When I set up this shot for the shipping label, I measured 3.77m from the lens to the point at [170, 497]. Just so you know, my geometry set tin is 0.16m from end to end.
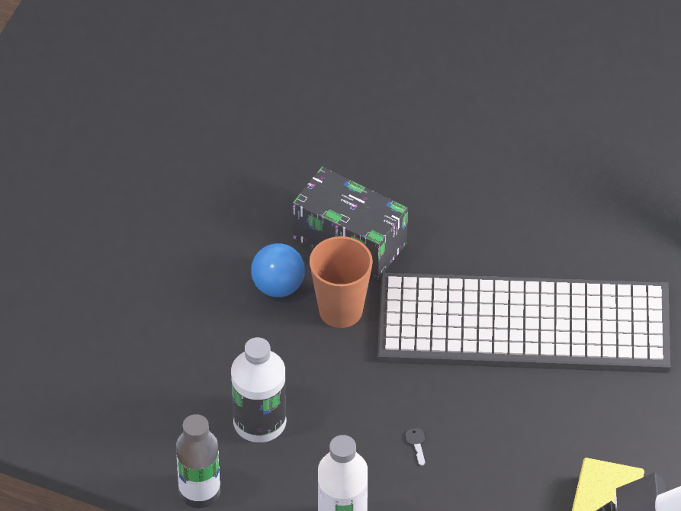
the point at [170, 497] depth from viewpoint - 3.77m
